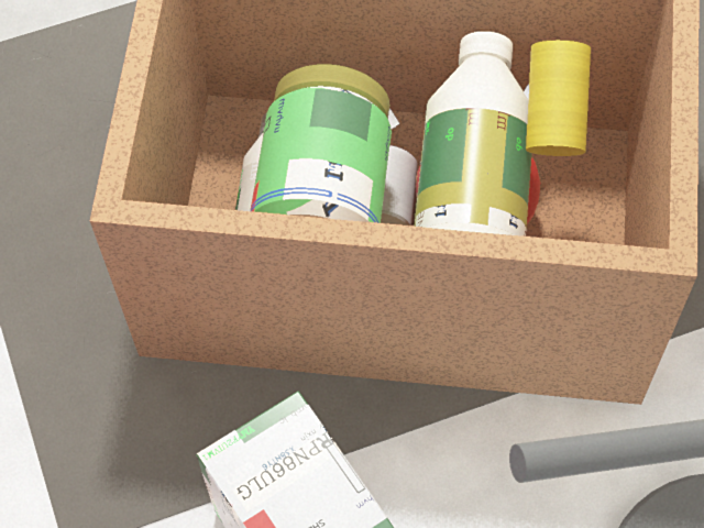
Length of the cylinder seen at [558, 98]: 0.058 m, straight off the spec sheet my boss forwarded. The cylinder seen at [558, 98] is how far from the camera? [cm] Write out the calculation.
Physical size ≈ 5.8 cm, as given
Edges: (555, 155), (561, 41)
Size in the image = sqrt((561 - 555)^2 + (155 - 41)^2) = 114 px
Focal length ≈ 1480 px
Distance from the camera = focal length * physical size / size in the image = 1480 * 5.8 / 114 = 75.3 cm
